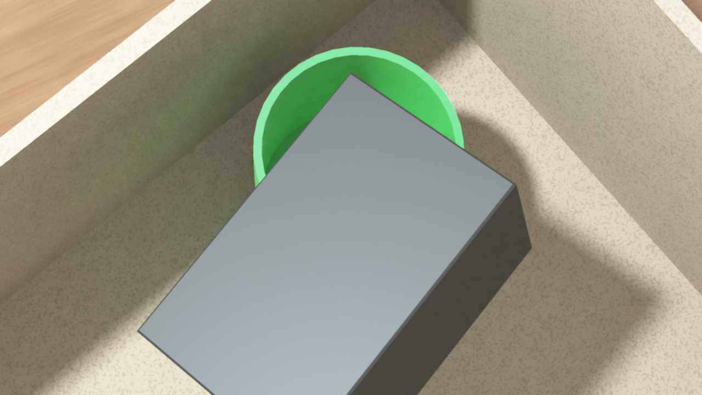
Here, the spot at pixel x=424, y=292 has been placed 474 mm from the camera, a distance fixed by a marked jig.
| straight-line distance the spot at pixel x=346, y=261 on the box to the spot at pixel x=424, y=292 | 33 mm. |
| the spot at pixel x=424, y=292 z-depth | 474 mm. |
